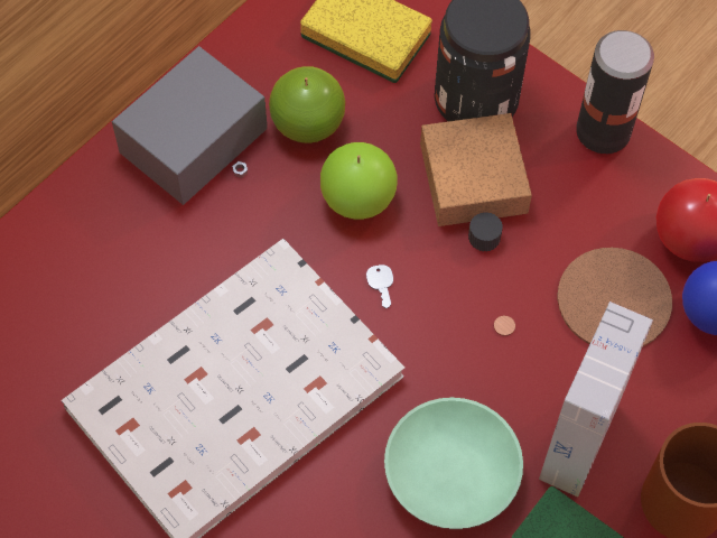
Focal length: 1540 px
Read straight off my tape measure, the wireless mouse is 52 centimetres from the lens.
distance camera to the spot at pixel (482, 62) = 138 centimetres
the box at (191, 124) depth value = 142 centimetres
